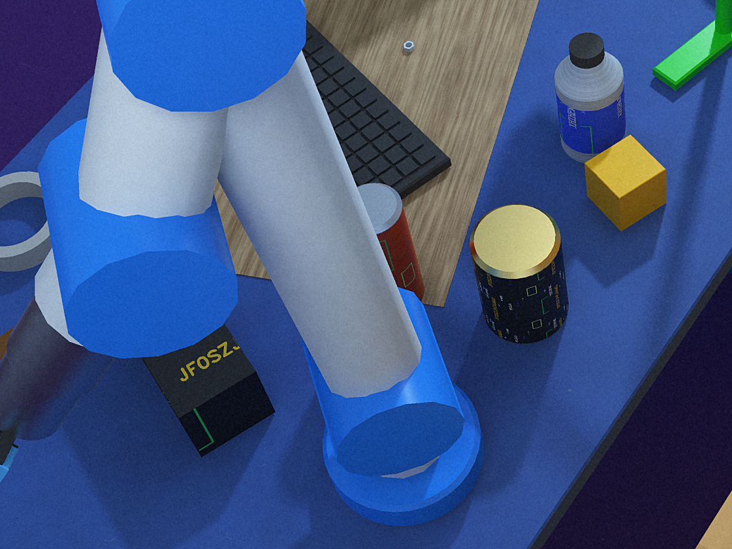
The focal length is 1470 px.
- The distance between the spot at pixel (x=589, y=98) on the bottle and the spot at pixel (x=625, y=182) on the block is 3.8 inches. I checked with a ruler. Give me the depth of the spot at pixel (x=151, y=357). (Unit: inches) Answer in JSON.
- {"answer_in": 58.9}
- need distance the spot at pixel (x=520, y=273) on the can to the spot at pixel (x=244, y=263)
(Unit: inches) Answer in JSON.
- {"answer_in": 14.4}
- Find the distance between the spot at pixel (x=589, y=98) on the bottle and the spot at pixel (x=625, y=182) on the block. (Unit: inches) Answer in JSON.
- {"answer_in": 3.8}
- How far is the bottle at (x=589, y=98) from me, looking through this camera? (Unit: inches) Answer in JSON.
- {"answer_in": 61.2}
